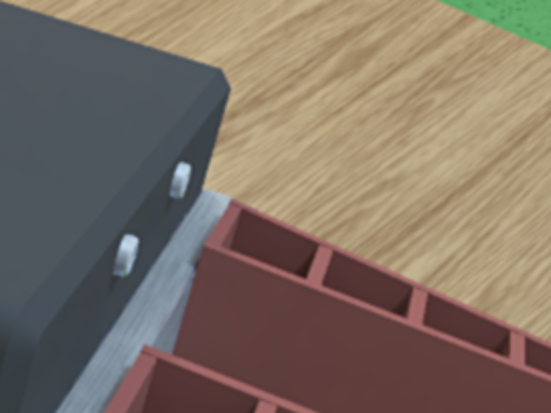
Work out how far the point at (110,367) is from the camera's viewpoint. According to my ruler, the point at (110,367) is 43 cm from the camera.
43 cm

